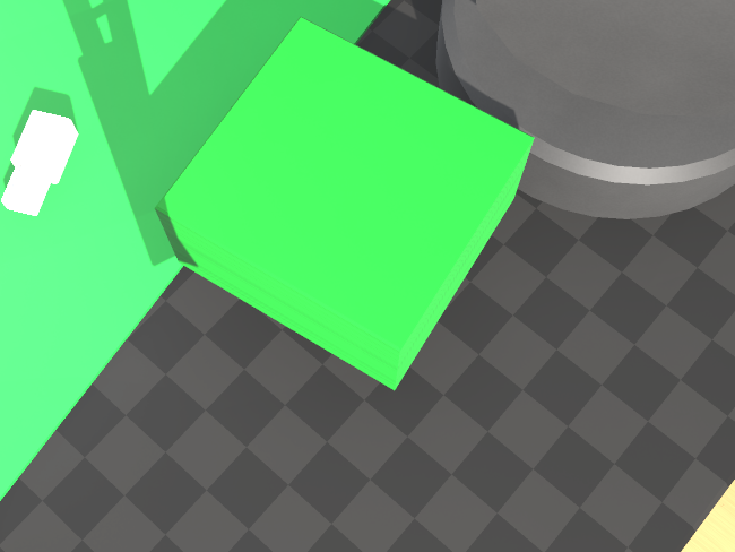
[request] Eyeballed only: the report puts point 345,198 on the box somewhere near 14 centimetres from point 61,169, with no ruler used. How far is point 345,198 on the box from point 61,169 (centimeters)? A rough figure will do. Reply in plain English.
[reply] That's roughly 12 centimetres.
